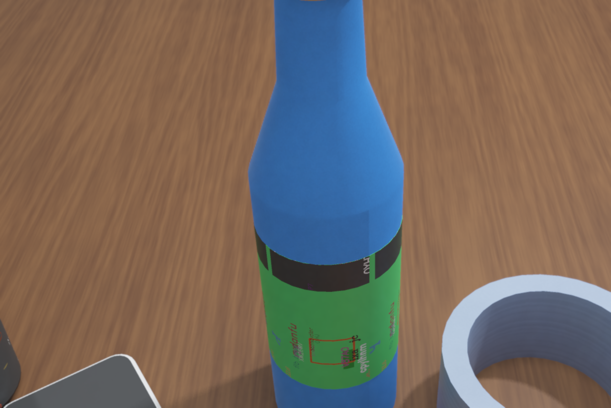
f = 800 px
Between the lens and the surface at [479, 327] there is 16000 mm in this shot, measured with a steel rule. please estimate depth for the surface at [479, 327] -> Roughly 371 mm. The 16000 mm figure must have the wrong number or unit.
